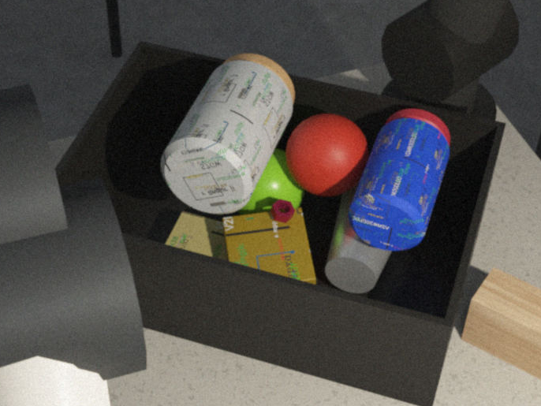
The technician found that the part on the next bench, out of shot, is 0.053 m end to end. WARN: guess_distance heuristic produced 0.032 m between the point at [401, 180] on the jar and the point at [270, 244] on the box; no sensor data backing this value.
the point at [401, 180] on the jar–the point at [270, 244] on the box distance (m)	0.141
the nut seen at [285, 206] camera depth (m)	1.032
